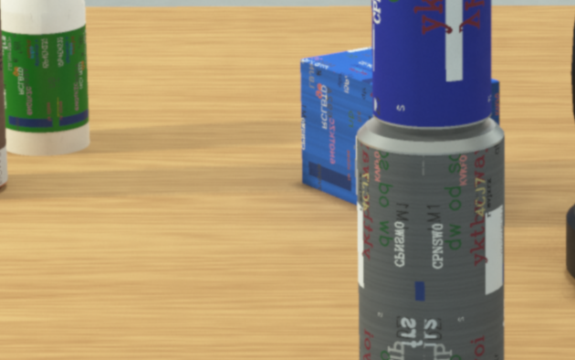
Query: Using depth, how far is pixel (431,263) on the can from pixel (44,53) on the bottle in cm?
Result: 60 cm
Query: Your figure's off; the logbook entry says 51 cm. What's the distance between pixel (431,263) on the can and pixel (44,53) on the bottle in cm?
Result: 51 cm
